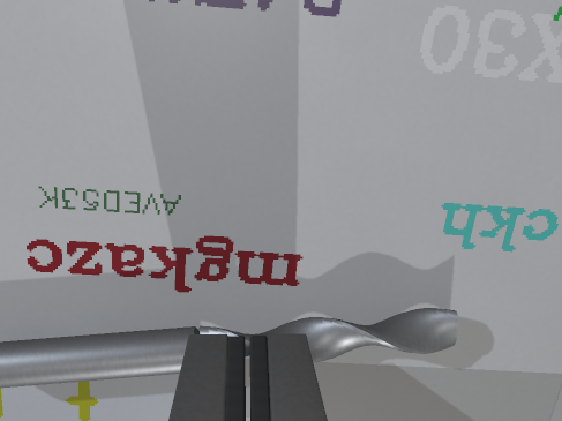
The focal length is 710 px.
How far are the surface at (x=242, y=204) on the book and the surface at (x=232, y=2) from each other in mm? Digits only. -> 29
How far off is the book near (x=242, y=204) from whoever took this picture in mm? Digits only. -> 106
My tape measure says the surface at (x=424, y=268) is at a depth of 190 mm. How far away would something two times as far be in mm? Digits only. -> 380
